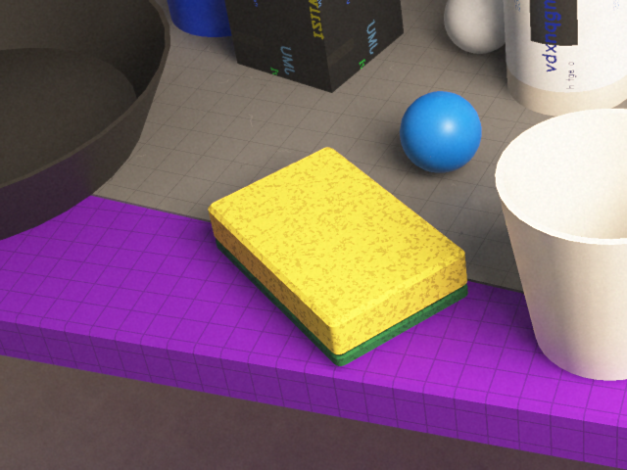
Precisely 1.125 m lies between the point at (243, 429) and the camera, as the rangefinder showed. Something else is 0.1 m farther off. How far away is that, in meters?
1.225 m.
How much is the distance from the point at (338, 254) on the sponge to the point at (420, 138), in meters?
Approx. 0.073 m.
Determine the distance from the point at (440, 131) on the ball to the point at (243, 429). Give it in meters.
Approx. 0.659 m.
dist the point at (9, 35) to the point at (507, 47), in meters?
Approx. 0.261 m.
